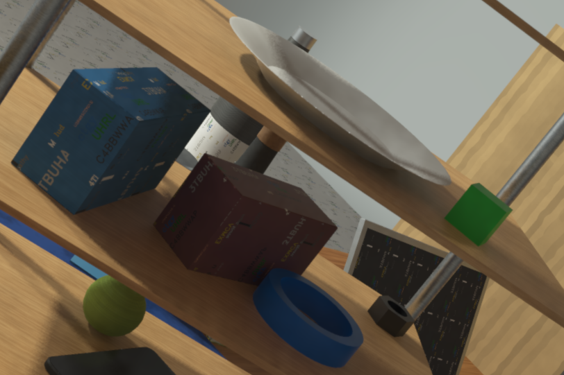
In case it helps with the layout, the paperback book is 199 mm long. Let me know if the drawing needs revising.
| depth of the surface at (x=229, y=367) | 1161 mm |
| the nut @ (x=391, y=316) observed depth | 1056 mm |
